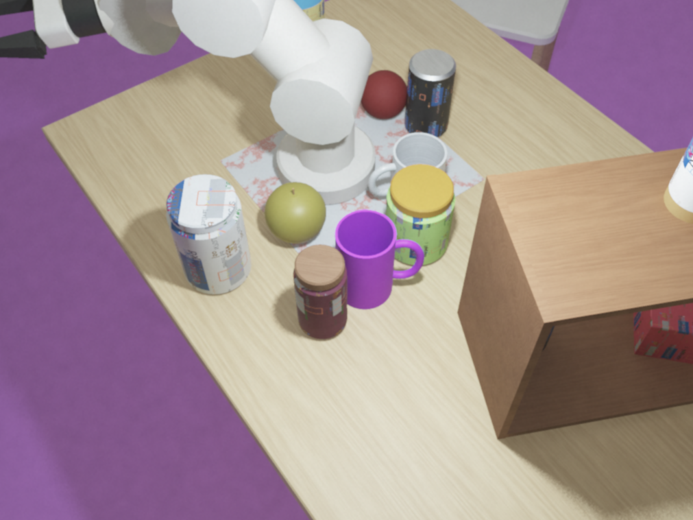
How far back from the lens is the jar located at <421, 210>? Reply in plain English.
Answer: The jar located at <421, 210> has a depth from the camera of 0.901 m.
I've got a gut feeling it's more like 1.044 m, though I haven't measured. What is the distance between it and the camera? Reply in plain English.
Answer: The camera is separated from the jar located at <421, 210> by 0.901 m.
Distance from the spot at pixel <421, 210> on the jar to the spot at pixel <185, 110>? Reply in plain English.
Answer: The straight-line distance between the spot at pixel <421, 210> on the jar and the spot at pixel <185, 110> is 0.467 m.
